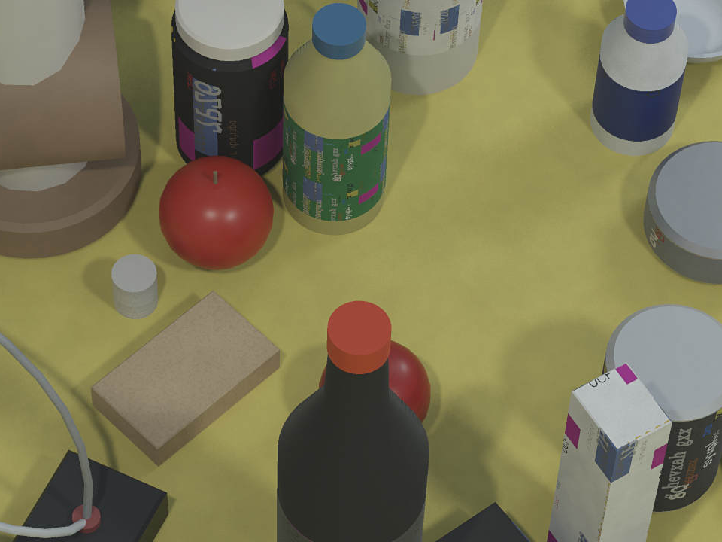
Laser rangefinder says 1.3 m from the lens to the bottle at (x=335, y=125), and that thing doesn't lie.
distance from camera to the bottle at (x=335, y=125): 1.3 m
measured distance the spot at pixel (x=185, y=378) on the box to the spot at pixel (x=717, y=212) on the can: 0.25 m
